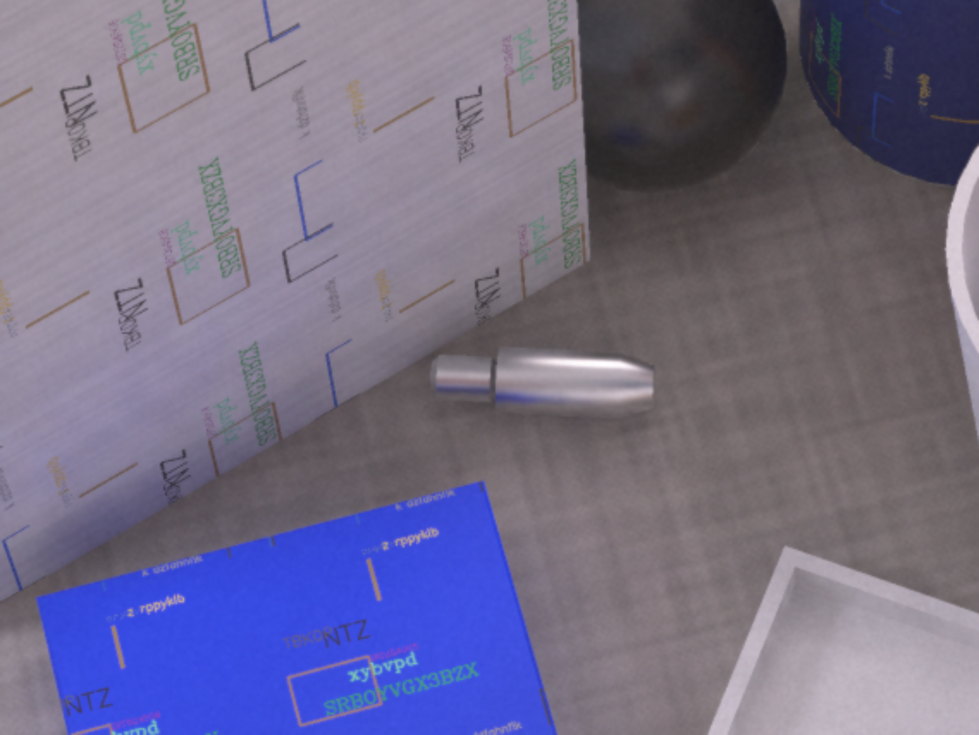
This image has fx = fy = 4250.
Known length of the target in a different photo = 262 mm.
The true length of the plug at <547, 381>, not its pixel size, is 46 mm.
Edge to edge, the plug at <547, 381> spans 14 mm.
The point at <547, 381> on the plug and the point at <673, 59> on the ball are 72 mm apart.
